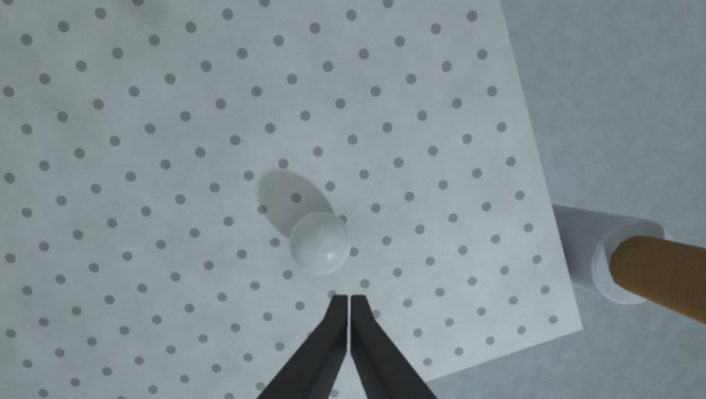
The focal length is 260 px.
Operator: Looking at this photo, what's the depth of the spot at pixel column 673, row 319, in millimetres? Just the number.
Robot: 1238
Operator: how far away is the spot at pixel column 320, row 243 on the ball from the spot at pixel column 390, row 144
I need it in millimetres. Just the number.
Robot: 121
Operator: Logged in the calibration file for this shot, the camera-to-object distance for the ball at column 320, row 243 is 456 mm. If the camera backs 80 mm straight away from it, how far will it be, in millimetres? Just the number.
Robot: 536
